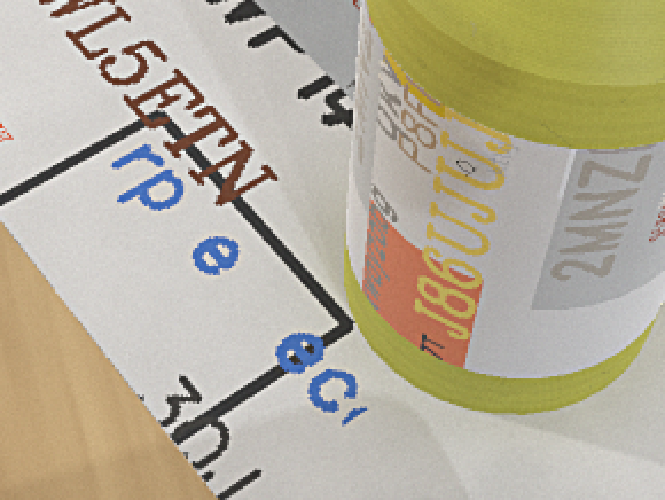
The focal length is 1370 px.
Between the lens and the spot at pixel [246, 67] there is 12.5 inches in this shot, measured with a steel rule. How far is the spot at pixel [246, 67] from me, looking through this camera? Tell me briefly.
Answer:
Based on your figure, 12.5 inches.
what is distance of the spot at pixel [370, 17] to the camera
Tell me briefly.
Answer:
8.4 inches.
